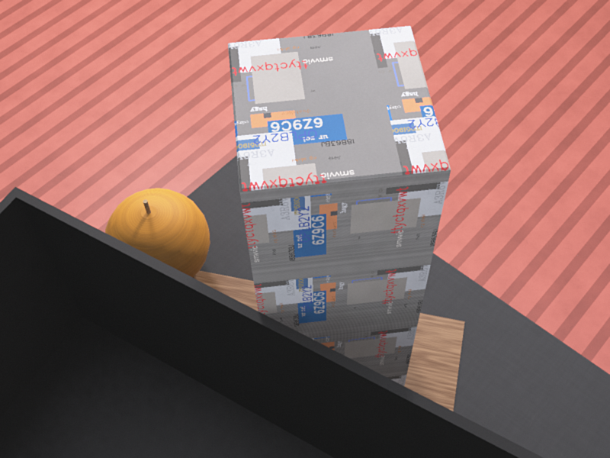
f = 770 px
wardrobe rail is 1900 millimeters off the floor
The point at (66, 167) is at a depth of 1497 millimeters.
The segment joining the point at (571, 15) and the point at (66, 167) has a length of 1134 millimeters.
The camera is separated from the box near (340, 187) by 253 millimeters.
